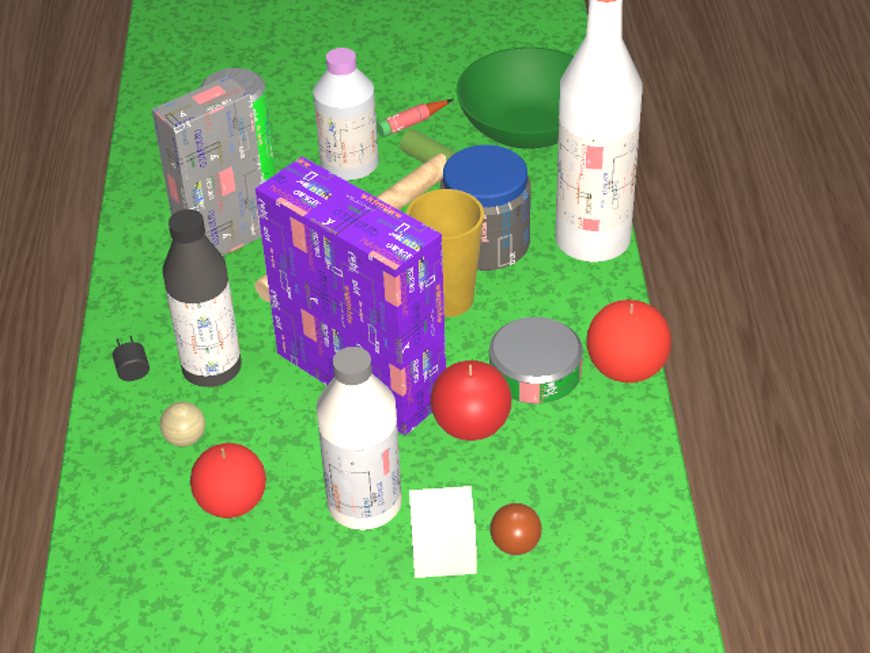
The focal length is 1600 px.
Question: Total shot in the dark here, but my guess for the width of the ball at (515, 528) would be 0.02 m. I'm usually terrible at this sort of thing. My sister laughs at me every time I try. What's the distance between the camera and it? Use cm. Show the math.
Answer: True size ≈ 4.1 cm
Edges: (491, 529), (541, 529)
Size in pixels = 541 - 491 = 50 px
Distance from the camera = focal length × true size / size in pixels = 1600 × 4.1 / 50 = 131.2 cm
